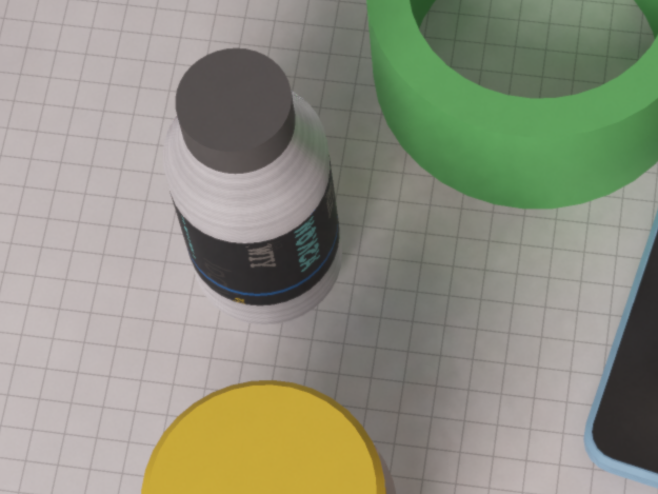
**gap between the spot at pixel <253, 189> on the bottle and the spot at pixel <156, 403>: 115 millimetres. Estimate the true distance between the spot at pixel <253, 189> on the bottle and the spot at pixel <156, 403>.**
115 millimetres

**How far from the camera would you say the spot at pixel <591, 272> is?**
779 millimetres

